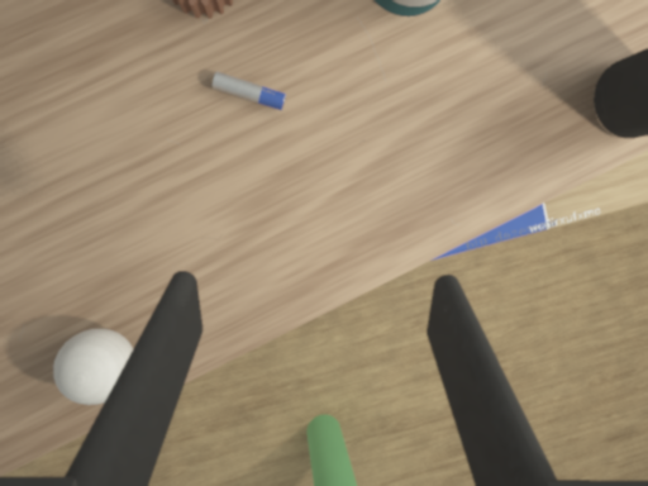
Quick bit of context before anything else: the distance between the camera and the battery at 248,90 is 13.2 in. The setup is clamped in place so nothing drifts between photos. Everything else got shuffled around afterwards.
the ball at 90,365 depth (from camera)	11.9 in
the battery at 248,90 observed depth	13.2 in
